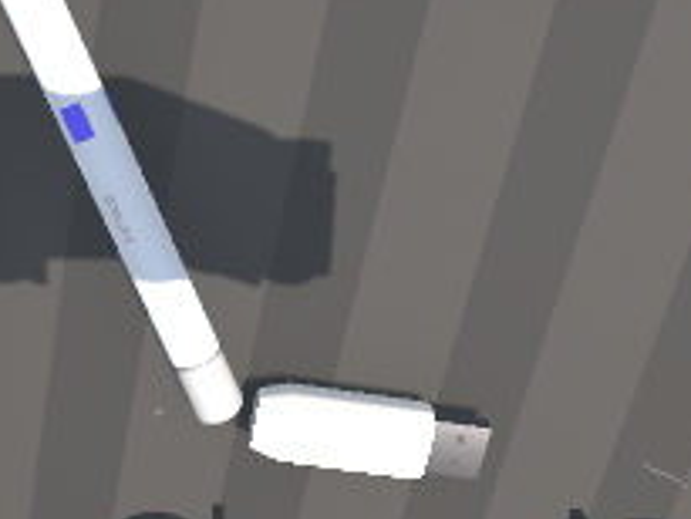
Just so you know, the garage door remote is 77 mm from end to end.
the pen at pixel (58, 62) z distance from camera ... 158 mm.
